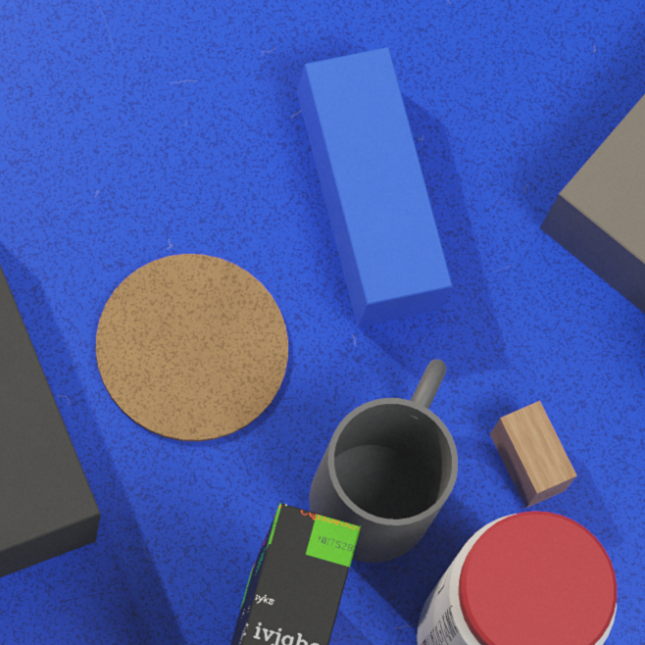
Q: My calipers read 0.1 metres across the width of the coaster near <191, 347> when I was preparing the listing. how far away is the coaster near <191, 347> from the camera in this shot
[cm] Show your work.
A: Physical size = 10.0 cm (given)
Edge pixels: (96, 347), (287, 347)
Apparent size = 287 - 96 = 191 px
Focal length: about 3340 px
Distance from the camera = focal length * physical size / apparent size = 3340 * 10.0 / 191 = 174.9 cm
